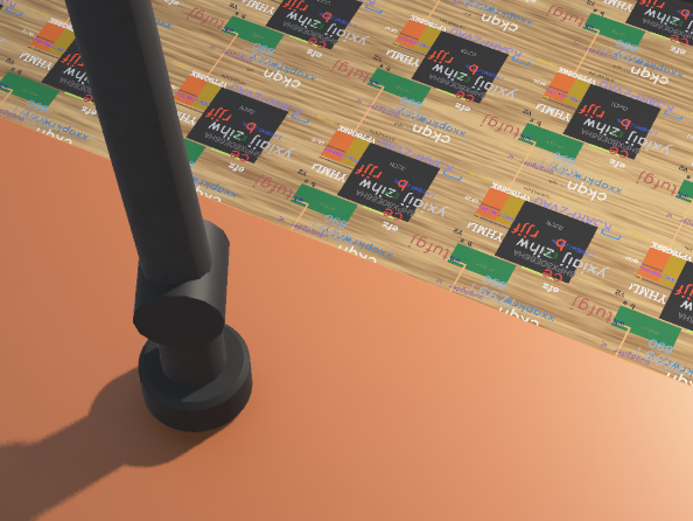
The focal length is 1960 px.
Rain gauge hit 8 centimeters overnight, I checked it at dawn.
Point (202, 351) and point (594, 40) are 135 centimeters apart.
